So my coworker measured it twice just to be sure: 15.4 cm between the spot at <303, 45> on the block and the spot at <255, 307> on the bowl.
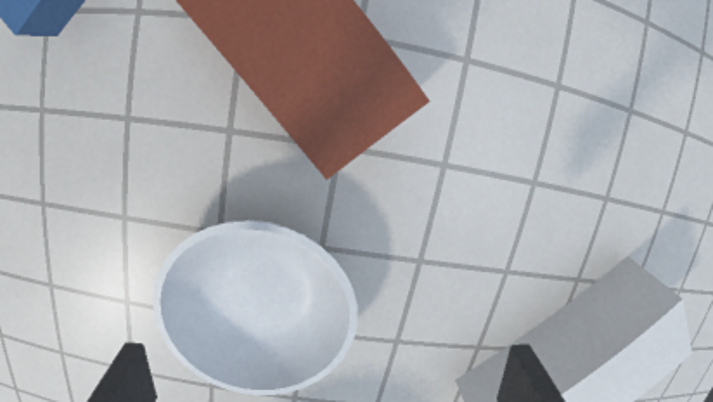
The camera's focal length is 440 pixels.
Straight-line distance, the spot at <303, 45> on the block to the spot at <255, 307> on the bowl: 15.4 cm.
